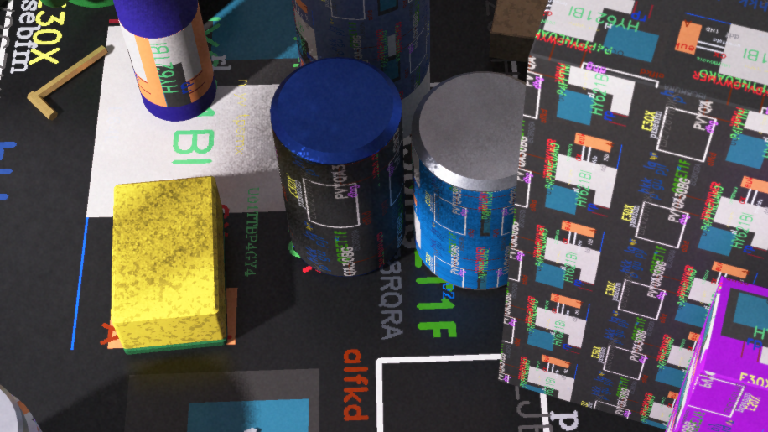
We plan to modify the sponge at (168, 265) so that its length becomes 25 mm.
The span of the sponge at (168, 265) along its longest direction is 92 mm.
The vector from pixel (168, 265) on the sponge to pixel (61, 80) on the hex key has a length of 176 mm.
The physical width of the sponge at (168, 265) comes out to 59 mm.
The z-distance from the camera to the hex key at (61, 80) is 844 mm.
